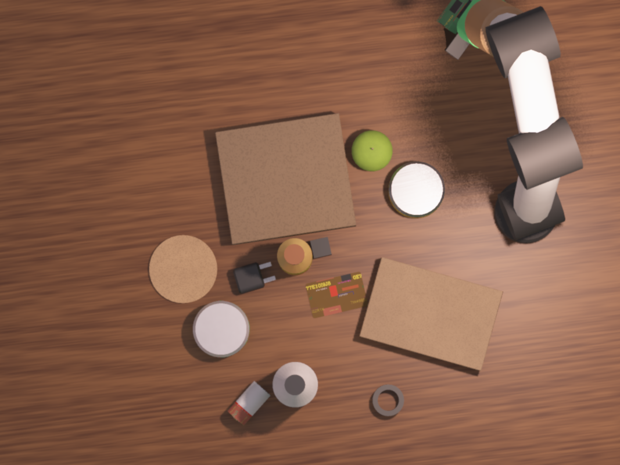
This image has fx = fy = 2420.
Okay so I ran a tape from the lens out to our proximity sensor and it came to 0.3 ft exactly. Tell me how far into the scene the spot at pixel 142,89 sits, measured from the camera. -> 12.1 ft.
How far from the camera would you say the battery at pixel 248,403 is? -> 11.9 ft.
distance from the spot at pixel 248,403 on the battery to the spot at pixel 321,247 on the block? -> 0.8 ft.
